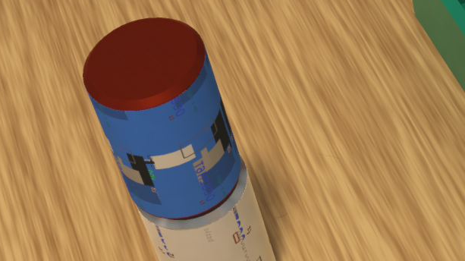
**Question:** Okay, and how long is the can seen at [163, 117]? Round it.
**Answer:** around 13 centimetres

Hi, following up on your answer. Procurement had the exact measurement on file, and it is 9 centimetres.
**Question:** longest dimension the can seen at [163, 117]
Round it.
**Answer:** From what you told me, 9 centimetres.

